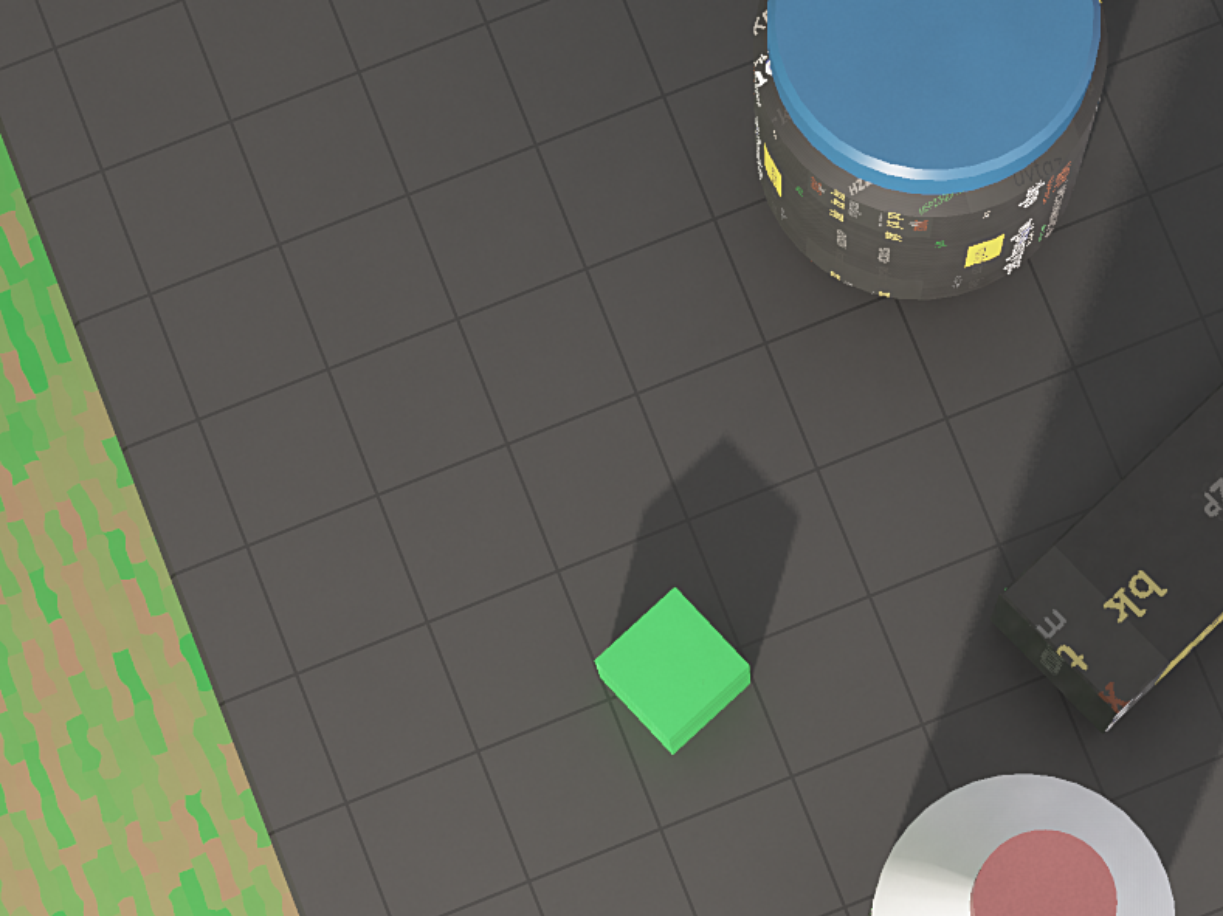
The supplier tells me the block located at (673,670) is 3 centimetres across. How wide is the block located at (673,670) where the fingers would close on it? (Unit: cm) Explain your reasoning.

True size: about 3.0 cm (from the question)
No estimate is needed, so the answer is 3.0 cm.
